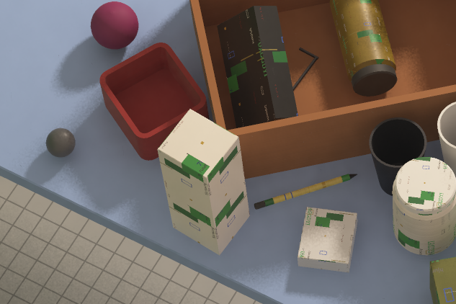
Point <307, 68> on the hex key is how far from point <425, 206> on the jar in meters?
0.34m

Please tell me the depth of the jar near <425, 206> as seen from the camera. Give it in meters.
2.81m

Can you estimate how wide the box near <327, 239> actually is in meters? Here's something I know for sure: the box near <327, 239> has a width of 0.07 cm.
0.07 cm can't be right. It looks like about 0.07m.

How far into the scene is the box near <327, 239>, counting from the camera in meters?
2.9m

